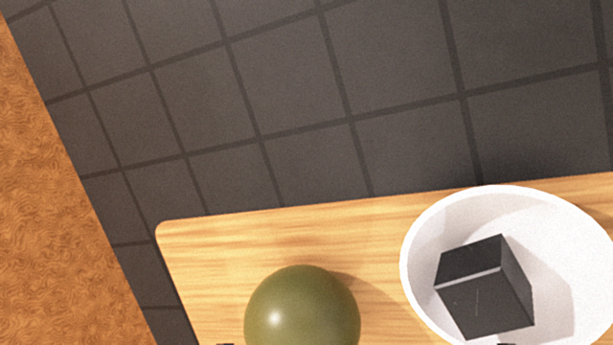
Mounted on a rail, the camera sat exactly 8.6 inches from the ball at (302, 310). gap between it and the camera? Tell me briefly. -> No need to estimate: it's 8.6 inches.
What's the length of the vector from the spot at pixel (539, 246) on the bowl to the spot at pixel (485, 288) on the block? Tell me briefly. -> I get 1.6 inches.
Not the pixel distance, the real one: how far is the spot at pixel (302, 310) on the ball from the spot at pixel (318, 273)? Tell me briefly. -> I get 1 inch.
